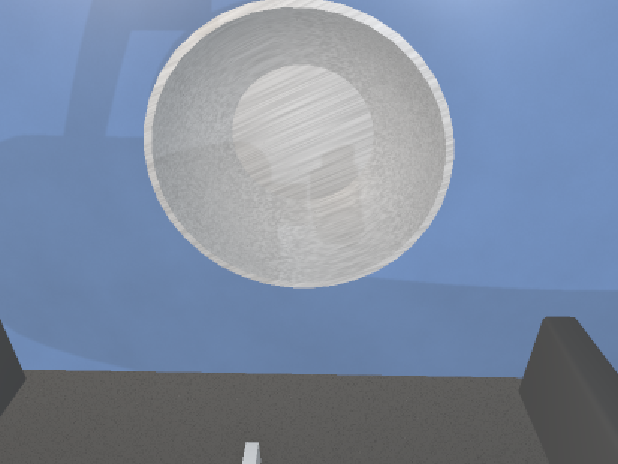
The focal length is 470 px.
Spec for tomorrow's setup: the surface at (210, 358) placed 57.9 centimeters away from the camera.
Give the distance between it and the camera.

29 centimeters

